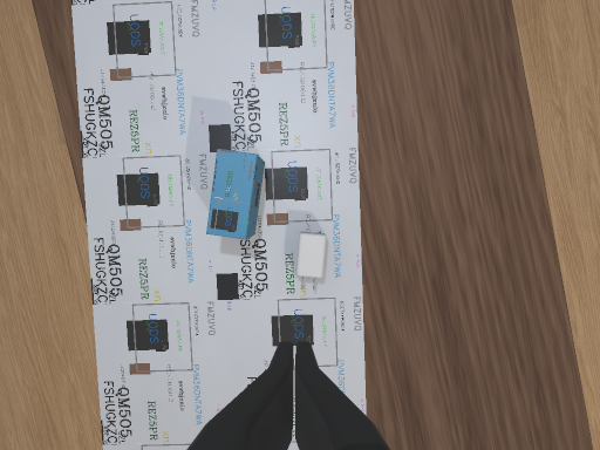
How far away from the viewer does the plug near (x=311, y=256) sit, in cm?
37.3 centimetres
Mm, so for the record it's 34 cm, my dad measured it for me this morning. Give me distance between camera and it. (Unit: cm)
34 centimetres
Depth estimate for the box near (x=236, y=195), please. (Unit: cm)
30.5 centimetres
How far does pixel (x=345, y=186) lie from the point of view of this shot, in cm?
35.9 centimetres
